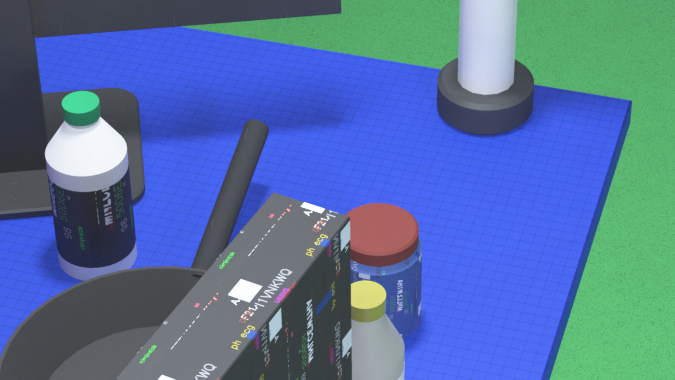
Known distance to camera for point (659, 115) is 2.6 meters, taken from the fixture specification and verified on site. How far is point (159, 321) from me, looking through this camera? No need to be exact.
Approximately 1.5 meters.
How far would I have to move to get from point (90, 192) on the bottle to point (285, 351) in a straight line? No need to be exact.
Approximately 0.4 meters.
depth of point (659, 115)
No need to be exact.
2.6 meters.
